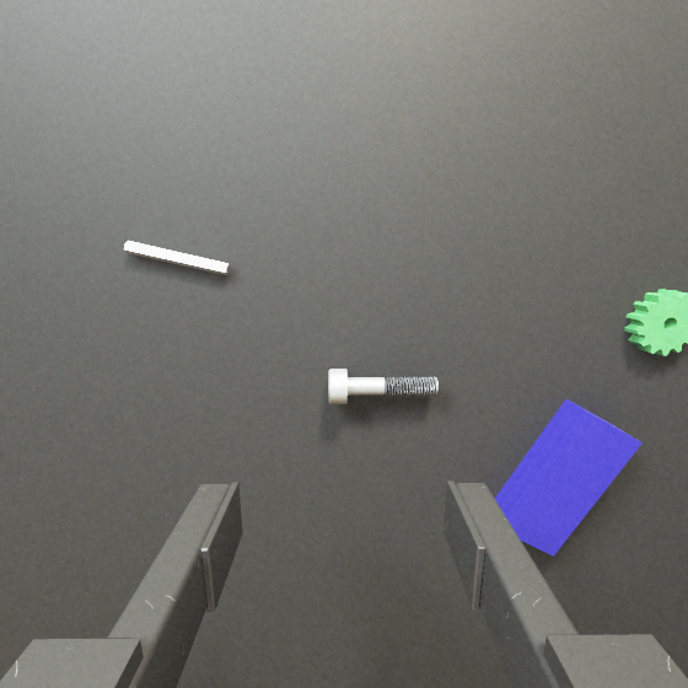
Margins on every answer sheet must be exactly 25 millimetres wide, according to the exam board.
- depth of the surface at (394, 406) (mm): 219
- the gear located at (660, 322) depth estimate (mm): 202
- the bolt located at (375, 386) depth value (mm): 201
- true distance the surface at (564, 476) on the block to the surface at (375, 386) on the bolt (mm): 115
